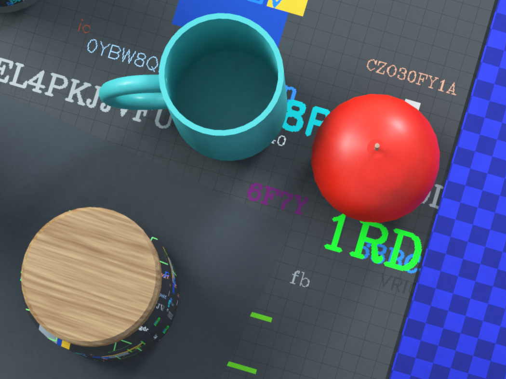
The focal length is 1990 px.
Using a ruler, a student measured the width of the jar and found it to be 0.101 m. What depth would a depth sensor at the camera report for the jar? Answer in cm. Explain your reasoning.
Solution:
Actual size ≈ 10.1 cm (your figure)
Opposite edges: (39, 329), (158, 241)
Apparent size = √((158 − 39)² + (329 − 241)²) = 148 px
Depth = focal length × actual size / apparent size = 1990 × 10.1 / 148 = 135.8 cm
